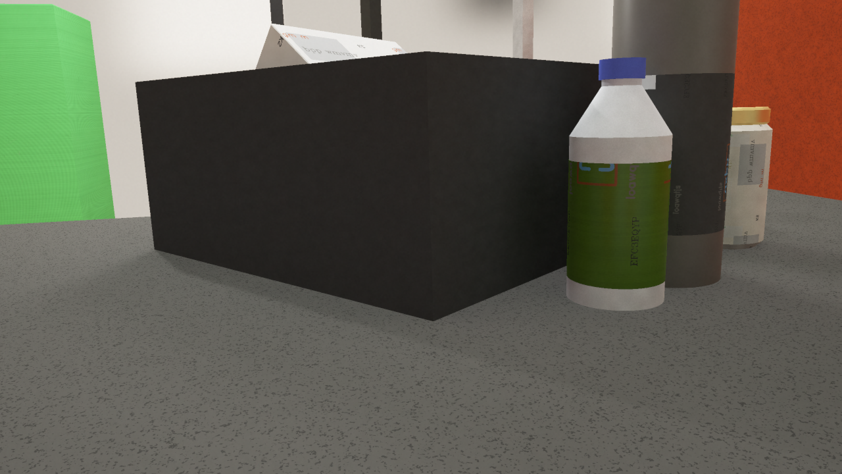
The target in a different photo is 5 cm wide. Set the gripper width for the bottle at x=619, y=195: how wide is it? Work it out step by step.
Distance ≈ 42.2 cm
Edges: (568, 182), (670, 185)
Apparent span = √((670 − 568)² + (185 − 182)²) = 102 px
Focal length ≈ 630 px
Physical span = distance × apparent span ÷ focal length = 42.2 × 102 ÷ 630 = 6.8 cm
